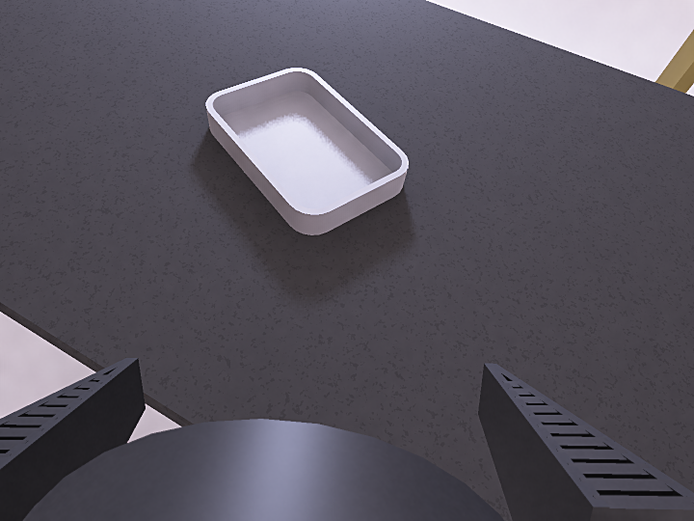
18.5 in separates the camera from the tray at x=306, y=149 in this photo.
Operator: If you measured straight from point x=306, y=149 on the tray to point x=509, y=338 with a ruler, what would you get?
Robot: 10.5 in
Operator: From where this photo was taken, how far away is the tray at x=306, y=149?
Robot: 18.5 in
